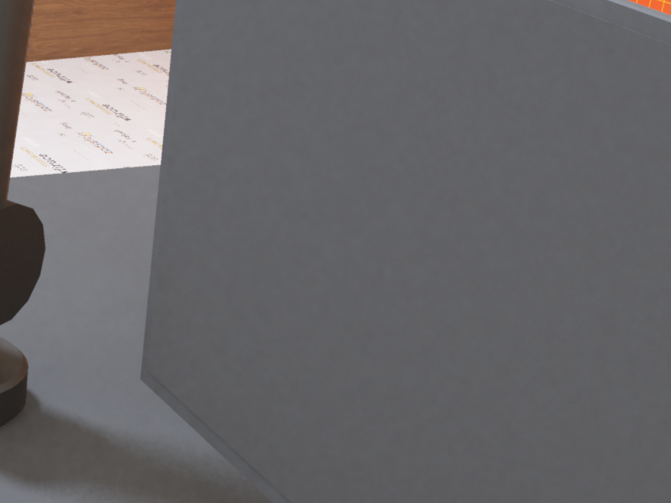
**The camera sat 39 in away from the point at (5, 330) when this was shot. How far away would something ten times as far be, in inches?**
390 in

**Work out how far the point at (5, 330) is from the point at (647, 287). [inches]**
24 in

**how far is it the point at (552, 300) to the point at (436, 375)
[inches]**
3 in

